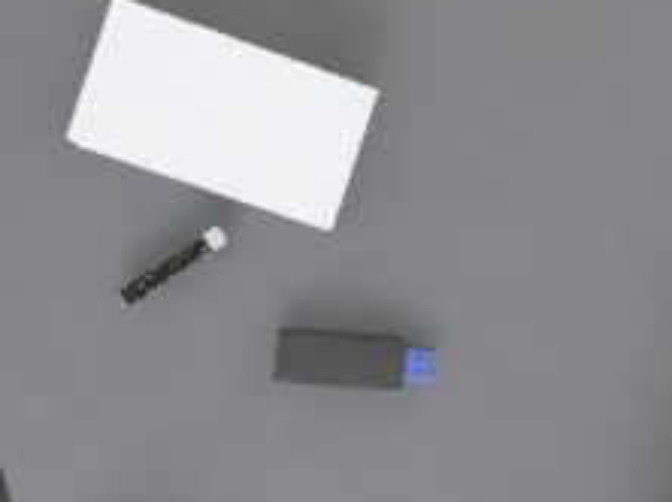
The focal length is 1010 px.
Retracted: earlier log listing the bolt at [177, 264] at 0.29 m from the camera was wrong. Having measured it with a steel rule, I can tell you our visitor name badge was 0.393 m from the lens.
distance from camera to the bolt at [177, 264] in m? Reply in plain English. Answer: The bolt at [177, 264] has a depth from the camera of 0.236 meters.
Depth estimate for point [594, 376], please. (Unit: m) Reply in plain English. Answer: Seen from the camera, point [594, 376] lies at a depth of 0.251 meters.
